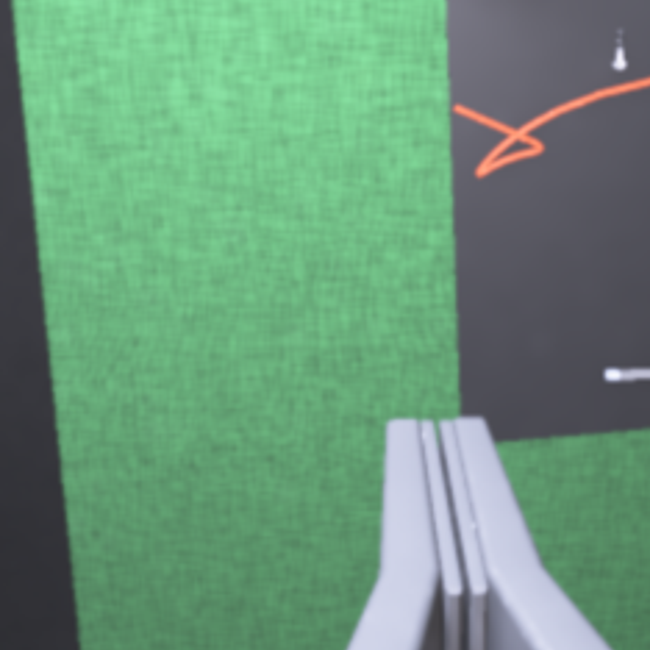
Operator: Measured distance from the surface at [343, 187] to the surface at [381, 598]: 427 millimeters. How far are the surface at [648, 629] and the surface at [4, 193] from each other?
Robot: 1128 millimeters
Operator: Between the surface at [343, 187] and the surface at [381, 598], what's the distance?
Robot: 427 millimeters
